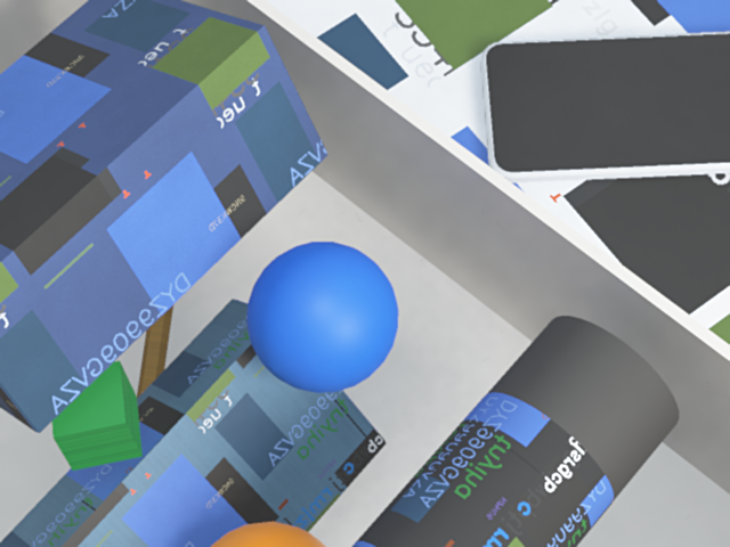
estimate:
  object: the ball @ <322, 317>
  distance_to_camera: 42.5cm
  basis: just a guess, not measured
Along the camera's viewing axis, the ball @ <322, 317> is 56cm out.
